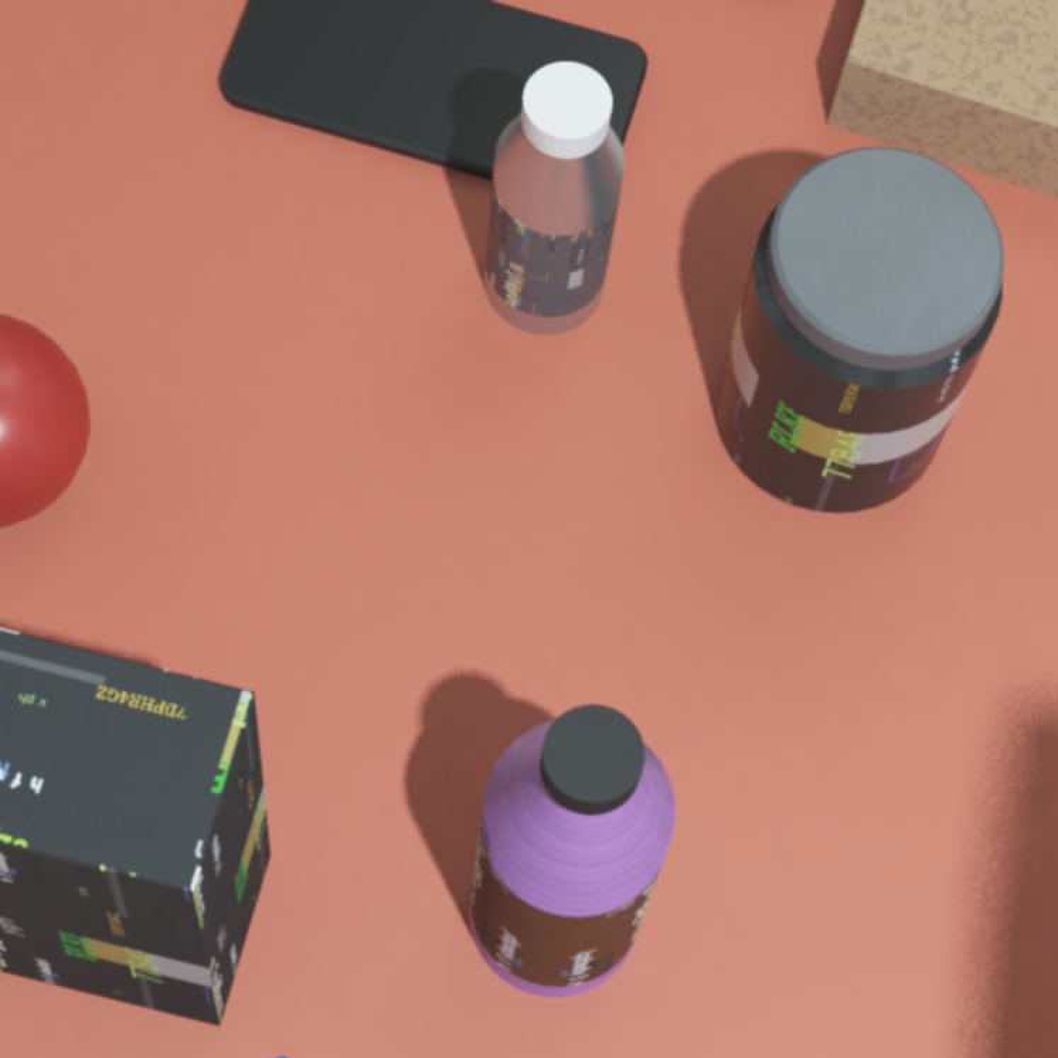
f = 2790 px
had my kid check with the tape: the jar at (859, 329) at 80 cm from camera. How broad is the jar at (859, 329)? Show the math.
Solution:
Distance ≈ 80.0 cm (from the question)
Endpoints: (747, 282), (969, 377)
Apparent span = √((969 − 747)² + (377 − 282)²) = 241 px
Actual span = distance × apparent span ÷ focal length = 80.0 × 241 ÷ 2790 = 6.9 cm
